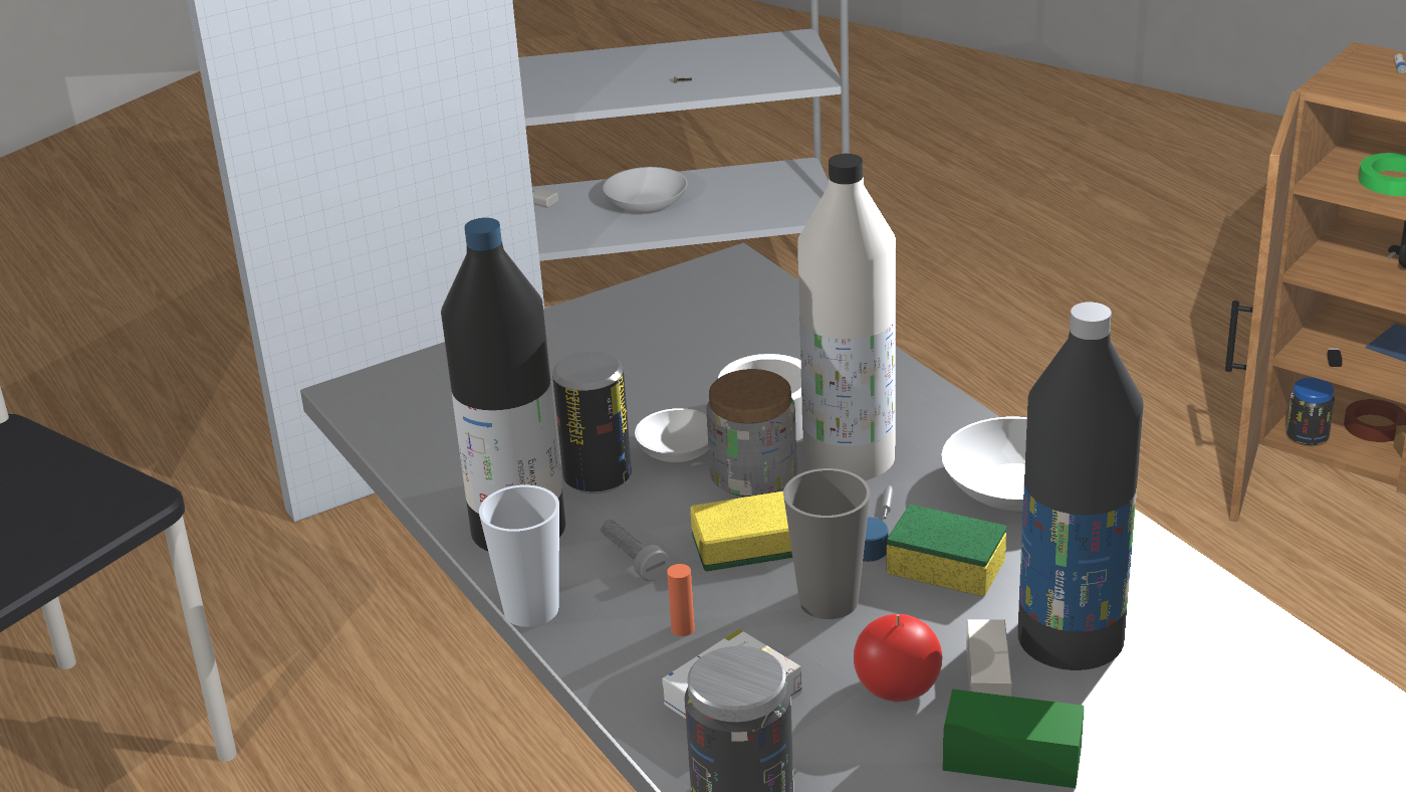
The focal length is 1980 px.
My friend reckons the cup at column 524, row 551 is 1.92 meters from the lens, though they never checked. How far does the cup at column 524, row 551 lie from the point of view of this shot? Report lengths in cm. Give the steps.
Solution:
Actual size ≈ 5.7 cm
Edge pixels: (490, 556), (558, 556)
Apparent size = 558 − 490 = 68 px
Distance from the camera = focal length × actual size / apparent size = 1980 × 5.7 / 68 = 166.0 cm
